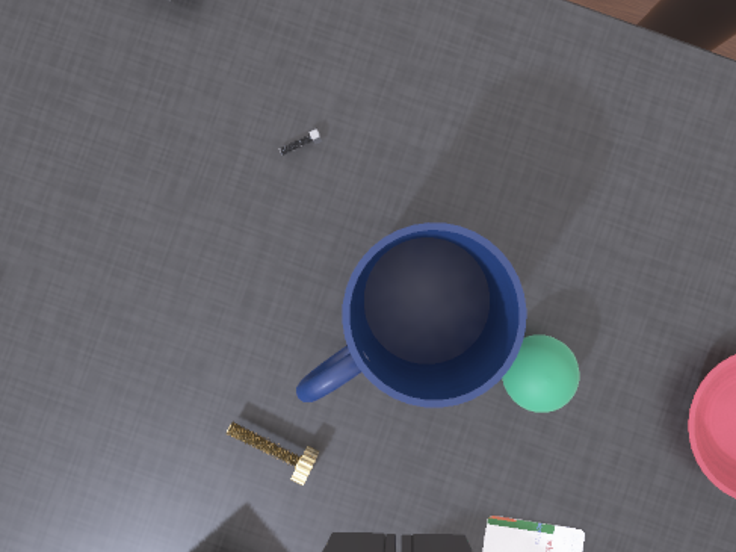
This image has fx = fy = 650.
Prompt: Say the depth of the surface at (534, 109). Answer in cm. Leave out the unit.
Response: 35.6

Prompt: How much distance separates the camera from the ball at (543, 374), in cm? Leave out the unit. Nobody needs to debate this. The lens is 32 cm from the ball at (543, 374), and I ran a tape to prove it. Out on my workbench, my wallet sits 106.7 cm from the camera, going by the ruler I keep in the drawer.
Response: 32

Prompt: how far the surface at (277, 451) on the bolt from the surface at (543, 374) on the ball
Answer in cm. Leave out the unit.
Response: 14.6

